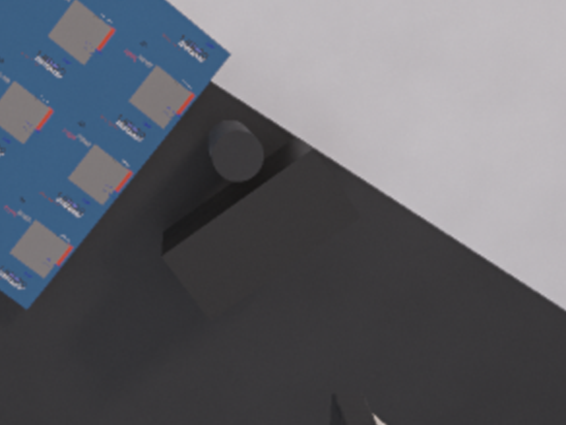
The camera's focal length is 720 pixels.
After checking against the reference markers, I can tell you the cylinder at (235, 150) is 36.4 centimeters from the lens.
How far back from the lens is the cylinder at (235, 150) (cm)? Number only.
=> 36.4
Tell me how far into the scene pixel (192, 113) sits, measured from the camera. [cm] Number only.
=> 41.6
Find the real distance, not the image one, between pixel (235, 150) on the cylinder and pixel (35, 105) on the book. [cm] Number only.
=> 12.1
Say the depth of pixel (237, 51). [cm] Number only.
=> 41.3
